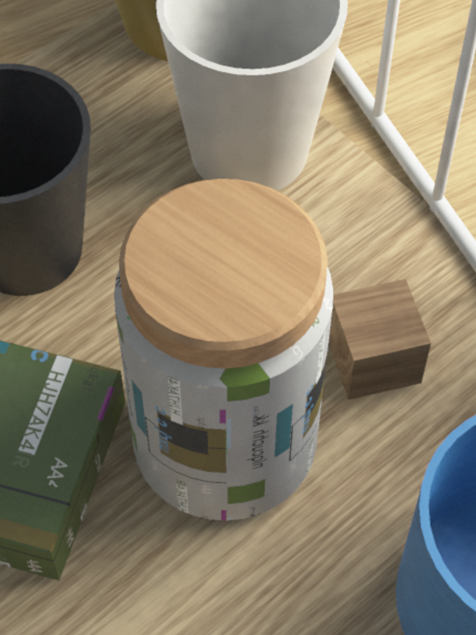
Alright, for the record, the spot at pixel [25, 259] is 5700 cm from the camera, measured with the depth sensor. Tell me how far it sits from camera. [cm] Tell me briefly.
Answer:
5700 cm can't be right. It looks like about 56.1 cm.
